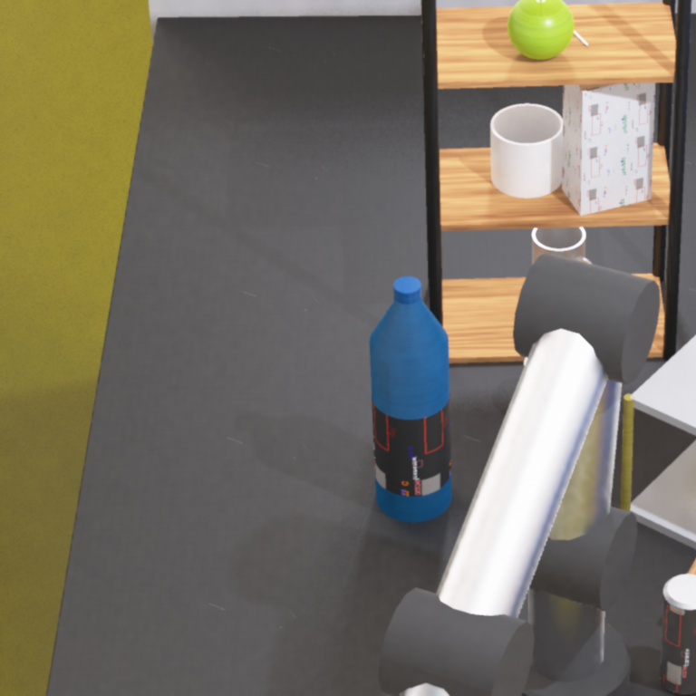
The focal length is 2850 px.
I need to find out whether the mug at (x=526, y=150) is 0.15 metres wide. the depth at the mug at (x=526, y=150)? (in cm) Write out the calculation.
True size ~ 8.4 cm
Edge pixels: (491, 150), (562, 150)
Size in pixels = 562 - 491 = 71 px
Distance from the camera = focal length * true size / size in pixels = 2850 * 8.4 / 71 = 337.2 cm
